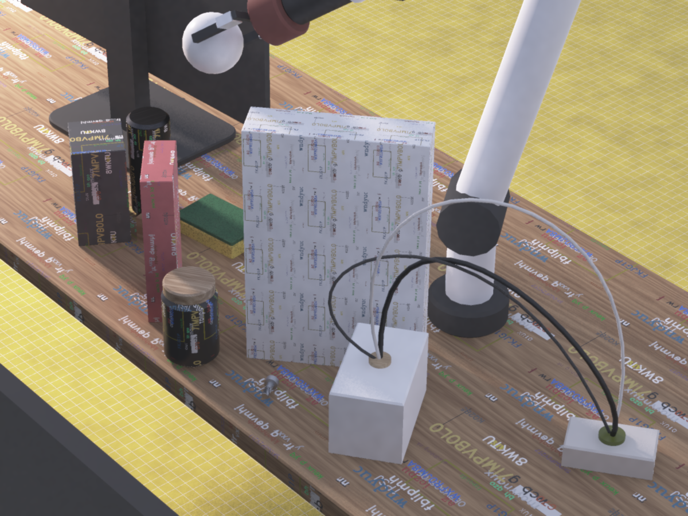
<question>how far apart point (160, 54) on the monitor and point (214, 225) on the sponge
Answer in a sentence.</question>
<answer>The 3D distance between point (160, 54) on the monitor and point (214, 225) on the sponge comes to 0.27 metres.</answer>
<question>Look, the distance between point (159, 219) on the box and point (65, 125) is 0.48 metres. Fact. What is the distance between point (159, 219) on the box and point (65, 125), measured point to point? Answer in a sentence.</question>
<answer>The segment joining point (159, 219) on the box and point (65, 125) has a length of 0.48 metres.</answer>
